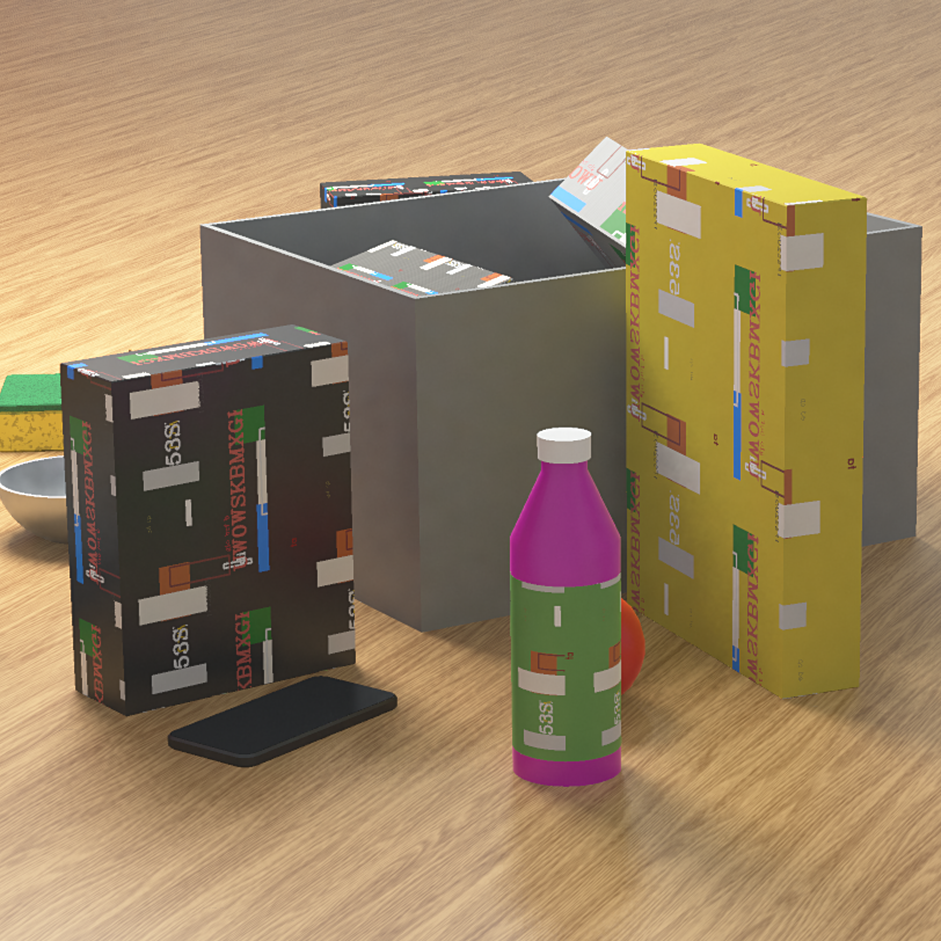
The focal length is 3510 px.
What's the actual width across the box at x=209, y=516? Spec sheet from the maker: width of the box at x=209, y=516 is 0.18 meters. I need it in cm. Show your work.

True size = 18.0 cm (your figure)
So the width is 18.0 cm.
